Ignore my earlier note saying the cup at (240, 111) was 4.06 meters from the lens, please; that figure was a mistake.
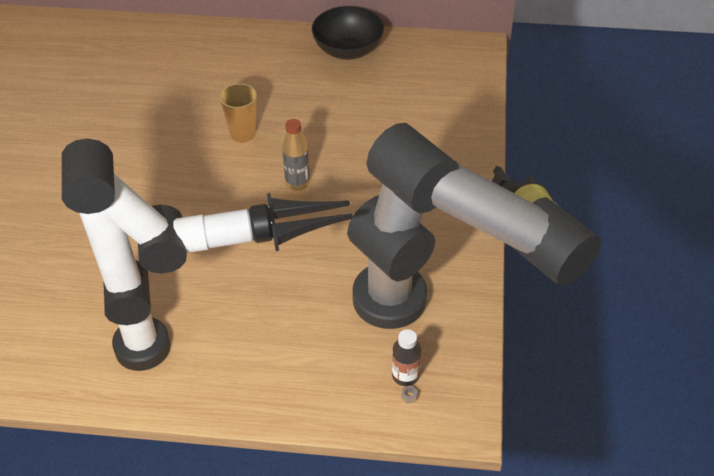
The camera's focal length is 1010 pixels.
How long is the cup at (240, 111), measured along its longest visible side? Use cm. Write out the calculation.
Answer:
Distance: about 210.7 cm
Opposite edges: (237, 83), (237, 141)
Size in the image = 141 - 83 = 58 px
True size = distance * size in the image / focal length = 210.7 * 58 / 1010 = 12.1 cm
